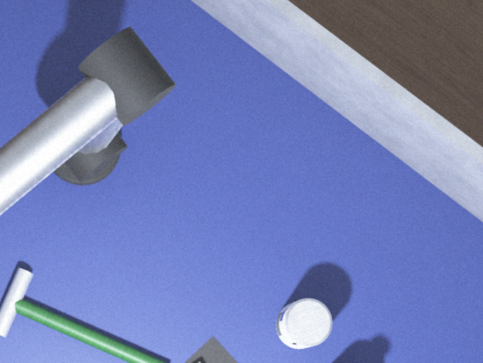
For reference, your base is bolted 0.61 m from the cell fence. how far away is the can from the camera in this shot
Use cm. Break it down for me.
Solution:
Actual span: about 9.2 cm
Endpoints: (276, 330), (331, 316)
Span in the image = sqrt((331 - 276)^2 + (330 - 316)^2) = 57 px
Focal length: about 1780 px
Depth = focal length * actual span / span in the image = 1780 * 9.2 / 57 = 287.3 cm
